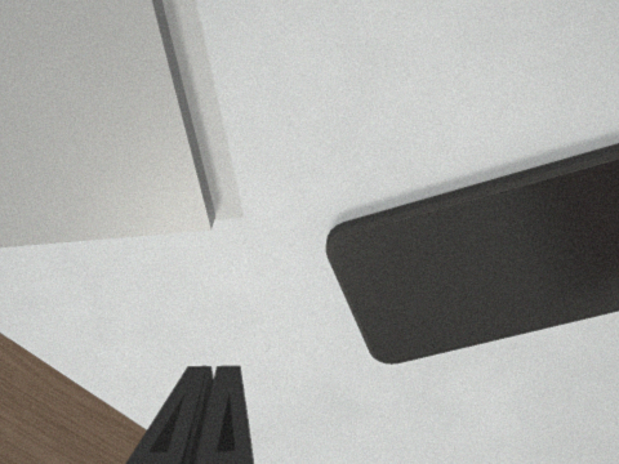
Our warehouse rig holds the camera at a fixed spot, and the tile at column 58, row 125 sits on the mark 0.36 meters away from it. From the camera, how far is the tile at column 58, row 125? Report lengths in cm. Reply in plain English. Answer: It's 36 cm, as stated.
